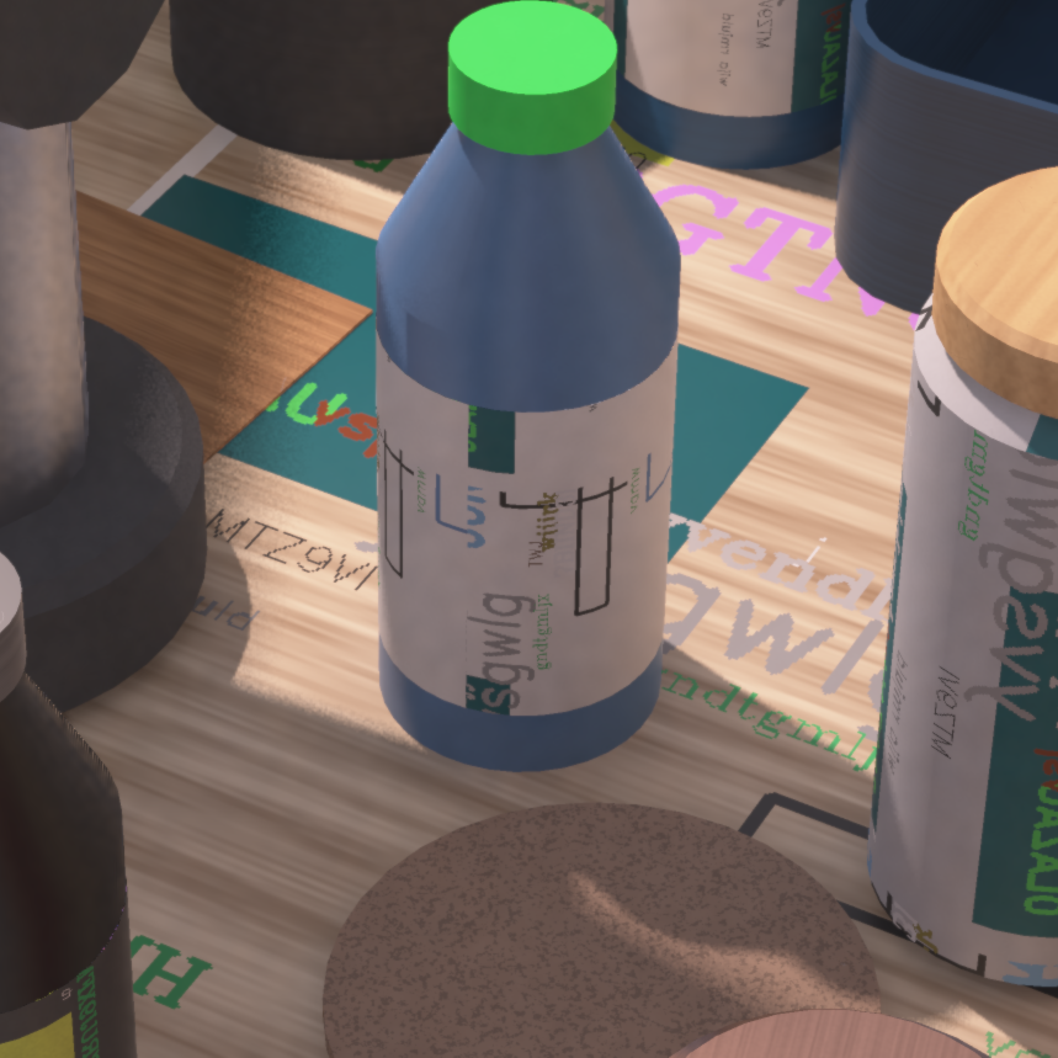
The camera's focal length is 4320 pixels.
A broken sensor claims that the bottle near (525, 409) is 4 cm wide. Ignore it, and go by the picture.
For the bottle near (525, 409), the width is 5.6 cm.
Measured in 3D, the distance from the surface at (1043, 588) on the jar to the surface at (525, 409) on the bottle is 10.7 cm.
